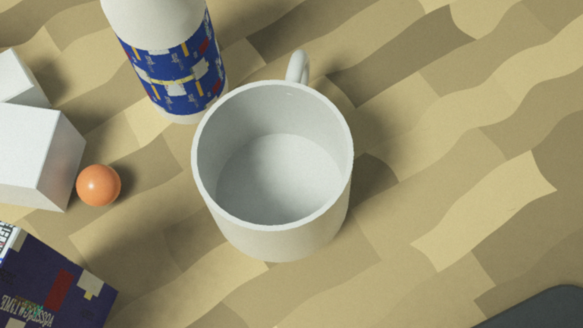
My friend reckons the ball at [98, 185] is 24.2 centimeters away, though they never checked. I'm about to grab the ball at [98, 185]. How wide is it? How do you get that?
Depth ≈ 44.1 cm
Edge pixels: (76, 185), (120, 185)
Apparent size = 120 - 76 = 44 px
Focal length ≈ 700 px
Real size = depth · apparent size / focal length = 44.1 · 44 / 700 = 2.8 cm
